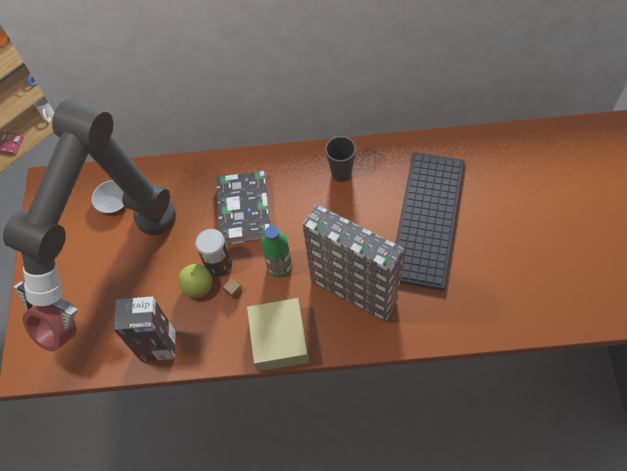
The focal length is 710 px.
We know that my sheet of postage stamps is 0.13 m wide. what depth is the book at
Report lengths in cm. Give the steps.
True span ≈ 12.2 cm
Edges: (218, 210), (268, 205)
Span in the image = √((268 − 218)² + (210 − 205)²) = 50 px
Depth = focal length × true span ÷ span in the image = 710 × 12.2 ÷ 50 = 173.2 cm
